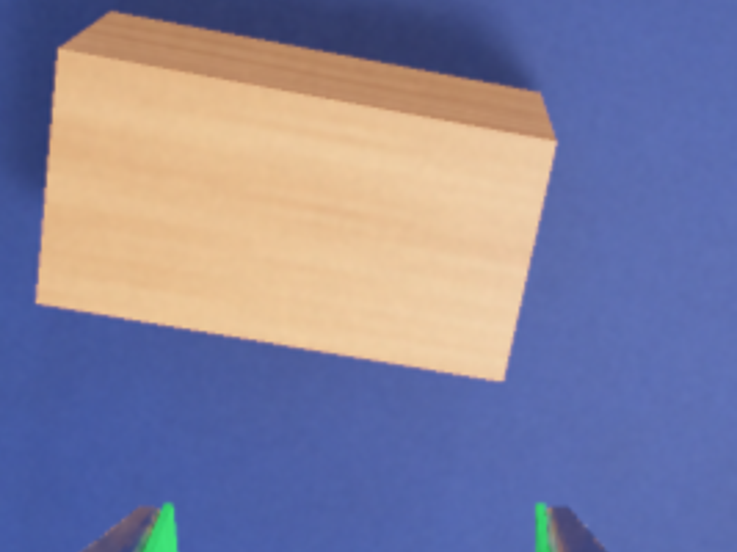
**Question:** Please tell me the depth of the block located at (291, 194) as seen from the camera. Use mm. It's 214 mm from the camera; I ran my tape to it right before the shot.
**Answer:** 214

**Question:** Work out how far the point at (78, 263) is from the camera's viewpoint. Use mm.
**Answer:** 220

